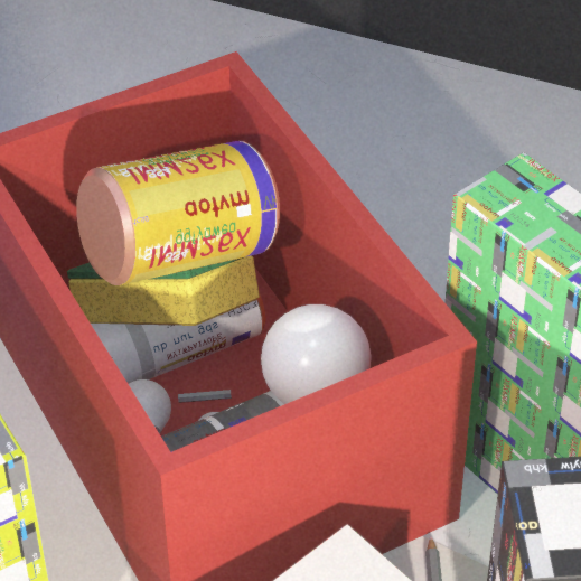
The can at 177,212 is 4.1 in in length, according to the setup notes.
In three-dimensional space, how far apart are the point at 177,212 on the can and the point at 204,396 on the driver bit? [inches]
5.7 in
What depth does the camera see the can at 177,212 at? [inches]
The depth is 35.5 in.
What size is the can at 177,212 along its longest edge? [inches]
It's 4.1 in, as stated.
